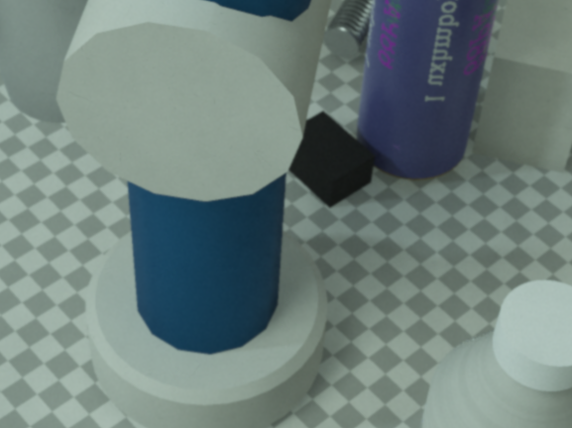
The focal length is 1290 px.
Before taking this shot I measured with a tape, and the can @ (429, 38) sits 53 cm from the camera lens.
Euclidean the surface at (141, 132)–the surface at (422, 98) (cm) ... 20.1
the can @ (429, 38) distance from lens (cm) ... 53
